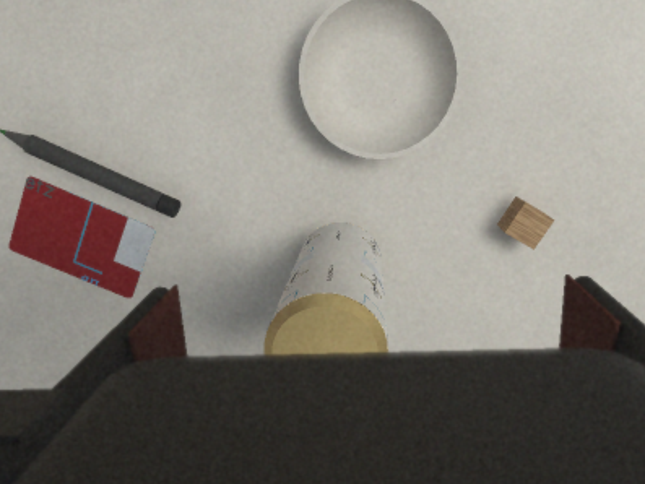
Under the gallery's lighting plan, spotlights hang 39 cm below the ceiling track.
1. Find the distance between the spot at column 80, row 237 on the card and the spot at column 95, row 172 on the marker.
5 cm
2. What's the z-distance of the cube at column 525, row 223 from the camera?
32 cm
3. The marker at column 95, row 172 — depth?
34.4 cm
